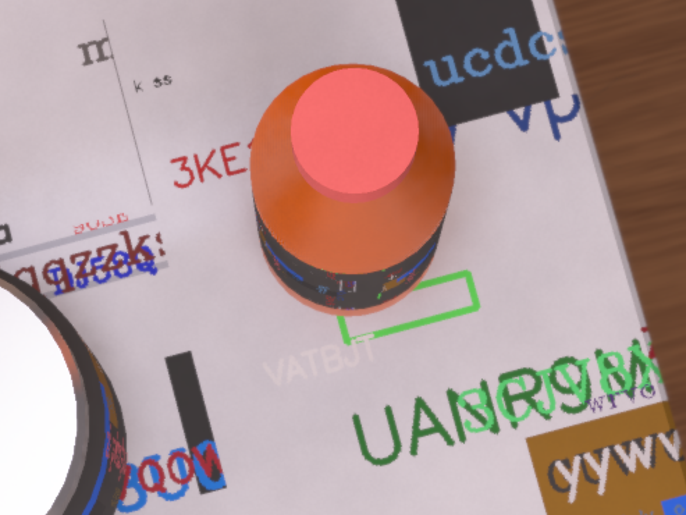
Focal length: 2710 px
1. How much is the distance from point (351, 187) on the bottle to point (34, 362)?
Somewhere around 3.7 inches.
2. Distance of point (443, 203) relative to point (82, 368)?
Straight line: 3.9 inches.
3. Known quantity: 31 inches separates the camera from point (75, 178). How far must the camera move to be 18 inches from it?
It works out to 13 inches.
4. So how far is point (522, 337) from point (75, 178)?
Straight line: 5.4 inches.
